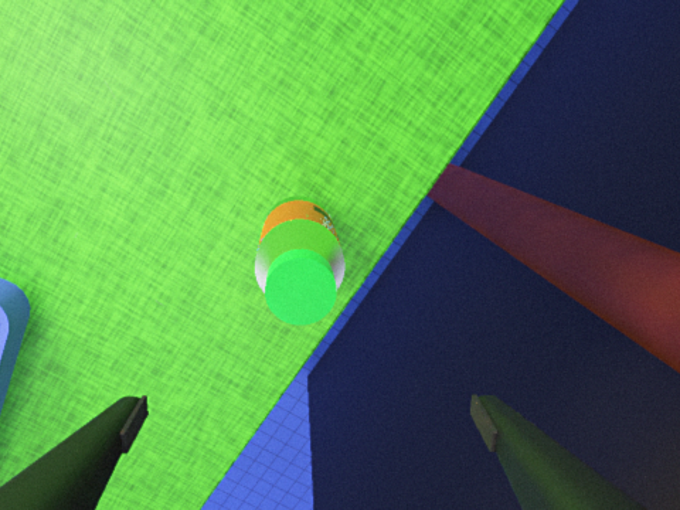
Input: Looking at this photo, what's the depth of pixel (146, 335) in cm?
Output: 32 centimeters
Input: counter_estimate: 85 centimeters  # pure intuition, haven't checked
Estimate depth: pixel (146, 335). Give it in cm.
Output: 32 centimeters
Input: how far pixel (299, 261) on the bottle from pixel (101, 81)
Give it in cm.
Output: 17 centimeters
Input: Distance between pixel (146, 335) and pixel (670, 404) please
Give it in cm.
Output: 42 centimeters
